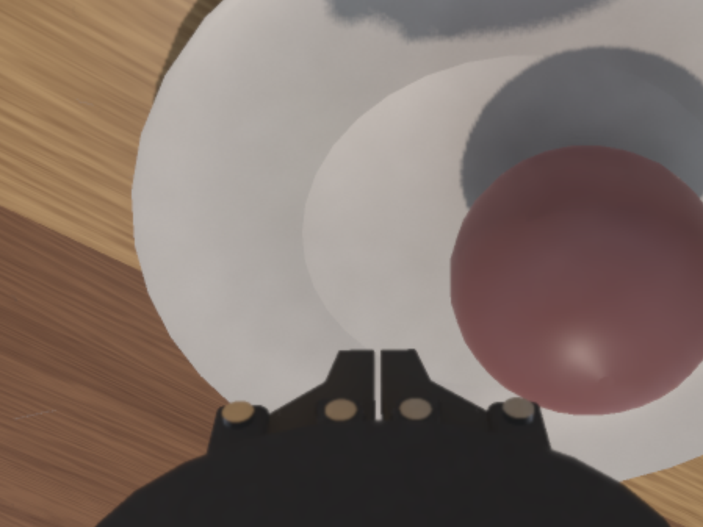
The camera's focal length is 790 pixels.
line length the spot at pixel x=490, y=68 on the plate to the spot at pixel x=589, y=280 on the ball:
0.064m
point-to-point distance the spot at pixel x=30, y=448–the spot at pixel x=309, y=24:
0.227m
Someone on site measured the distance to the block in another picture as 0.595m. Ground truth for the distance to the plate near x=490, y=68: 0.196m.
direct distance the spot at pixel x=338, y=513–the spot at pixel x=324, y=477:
0.004m
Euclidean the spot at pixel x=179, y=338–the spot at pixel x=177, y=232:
0.042m
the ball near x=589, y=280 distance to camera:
0.163m
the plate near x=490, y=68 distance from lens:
0.196m
